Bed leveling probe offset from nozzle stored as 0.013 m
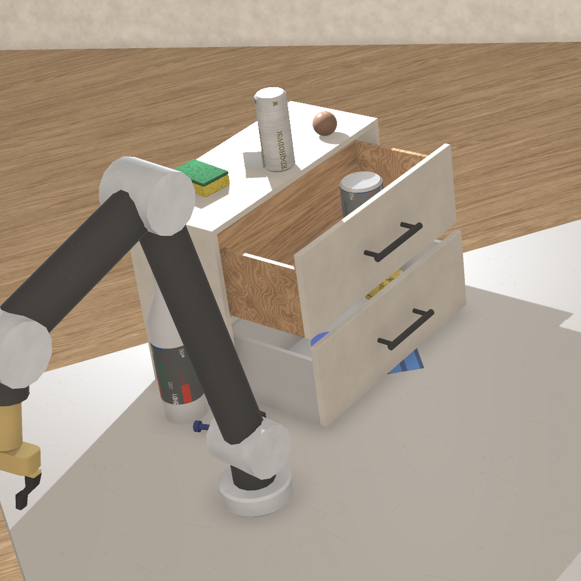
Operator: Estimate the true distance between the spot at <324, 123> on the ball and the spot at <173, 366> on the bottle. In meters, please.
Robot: Around 0.5 m, point to point.
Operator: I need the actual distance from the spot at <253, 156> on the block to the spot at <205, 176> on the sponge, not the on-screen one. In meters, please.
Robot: Around 0.1 m, point to point.
